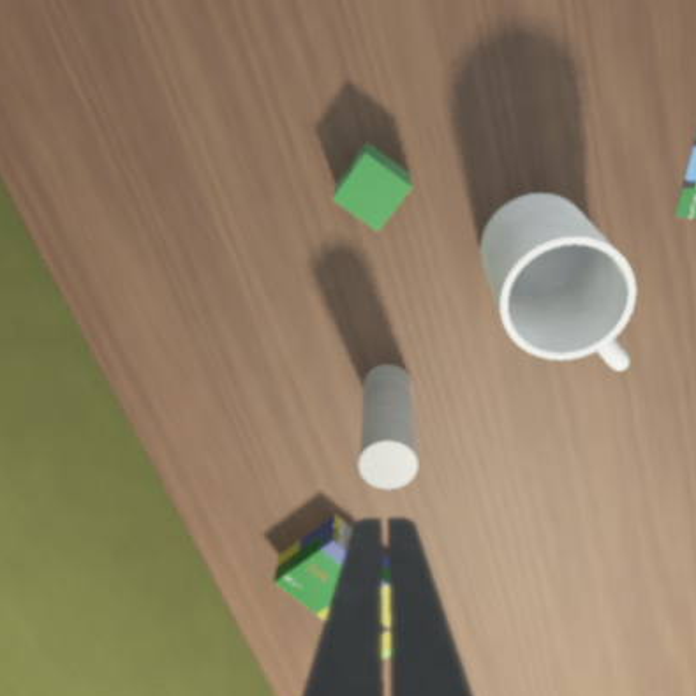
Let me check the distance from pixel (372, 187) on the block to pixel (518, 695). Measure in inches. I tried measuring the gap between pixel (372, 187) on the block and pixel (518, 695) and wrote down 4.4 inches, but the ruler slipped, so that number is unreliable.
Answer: Close to 18.5 inches.
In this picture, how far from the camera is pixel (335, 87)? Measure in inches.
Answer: I'd estimate 14.2 inches.
